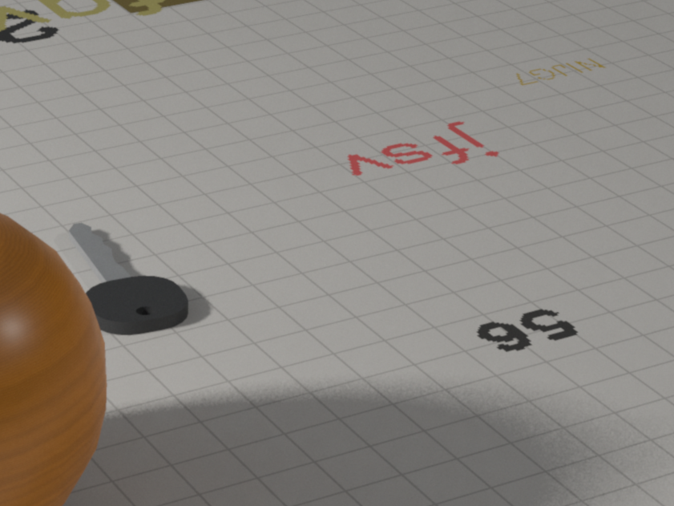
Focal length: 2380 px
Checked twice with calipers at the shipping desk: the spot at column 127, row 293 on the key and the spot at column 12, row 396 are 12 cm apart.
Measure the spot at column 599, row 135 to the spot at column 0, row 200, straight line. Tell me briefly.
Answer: 14.8 cm
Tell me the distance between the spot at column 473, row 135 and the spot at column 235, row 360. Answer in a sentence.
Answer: It comes to 12.9 cm.
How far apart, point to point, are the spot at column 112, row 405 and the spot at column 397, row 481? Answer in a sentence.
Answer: It comes to 6.2 cm.
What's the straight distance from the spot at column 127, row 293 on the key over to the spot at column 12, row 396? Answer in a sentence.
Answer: I get 12 cm.
